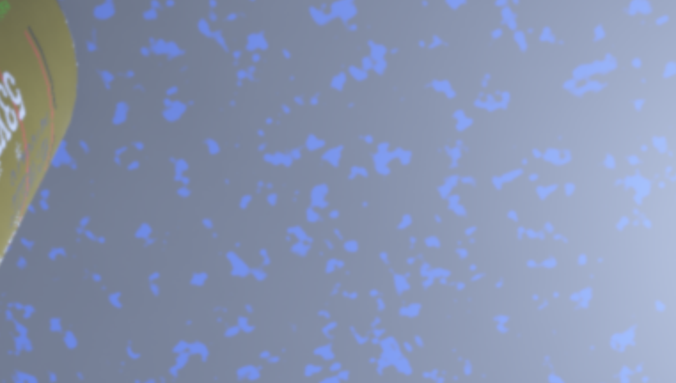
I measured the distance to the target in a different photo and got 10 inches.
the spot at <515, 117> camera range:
10 inches
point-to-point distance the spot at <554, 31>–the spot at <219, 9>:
3 inches
